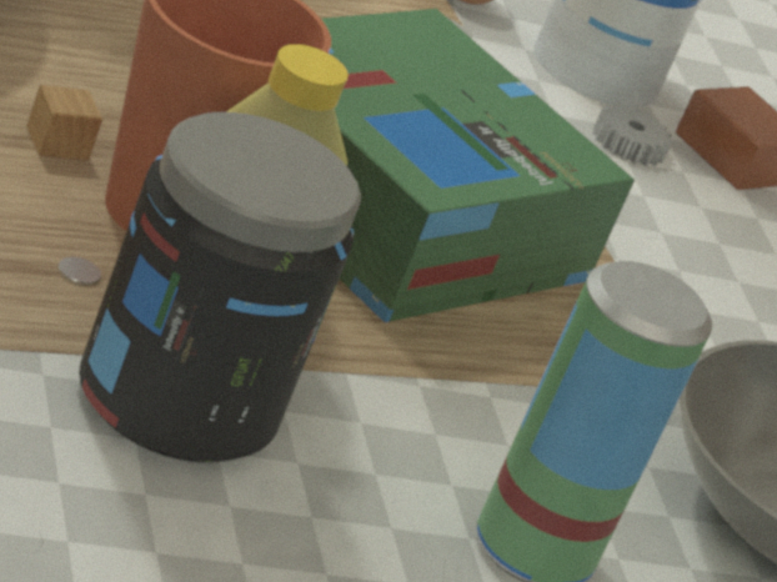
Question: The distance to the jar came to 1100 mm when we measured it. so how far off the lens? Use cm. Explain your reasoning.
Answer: Depth = 110.0 cm (as stated)
Answer: 110.0 cm
